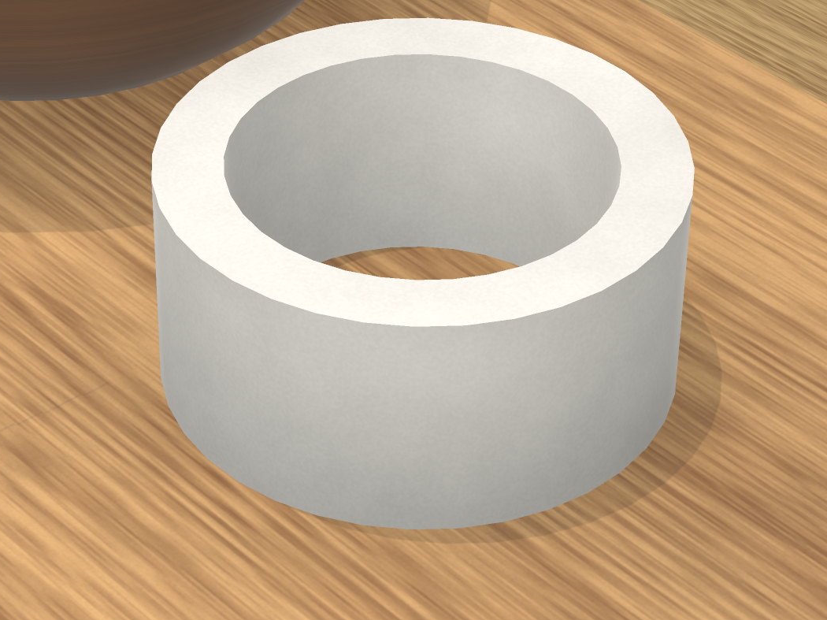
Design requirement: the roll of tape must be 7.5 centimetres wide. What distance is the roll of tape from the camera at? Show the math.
Real size ≈ 10.0 cm
Edges: (156, 273), (684, 273)
Apparent size = 684 - 156 = 528 px
Focal length ≈ 2960 px
Distance = focal length × real size / apparent size = 2960 × 10.0 / 528 = 56.1 cm
